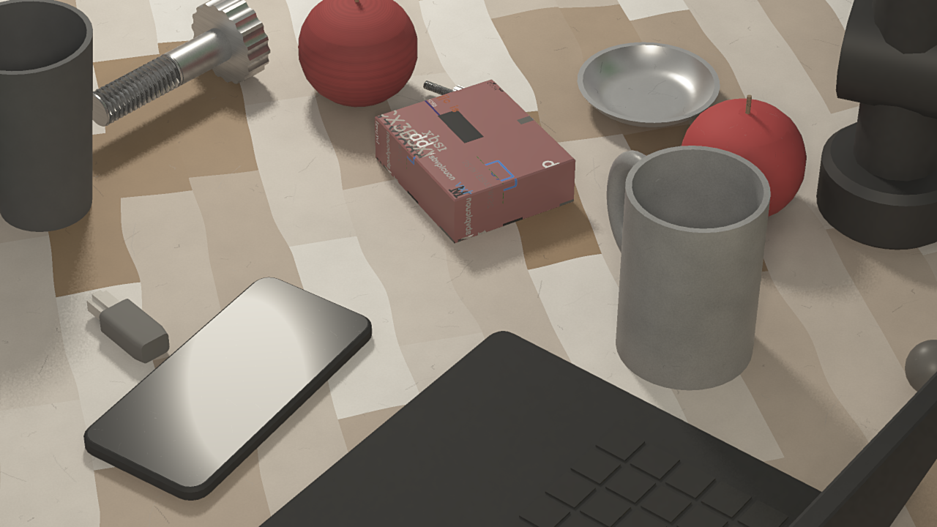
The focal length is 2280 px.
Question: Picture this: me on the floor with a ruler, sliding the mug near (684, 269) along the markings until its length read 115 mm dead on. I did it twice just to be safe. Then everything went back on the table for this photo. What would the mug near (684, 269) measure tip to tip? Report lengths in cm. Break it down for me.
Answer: Actual span: about 11.5 cm, as given
No estimate is needed, so the answer is 11.5 cm.
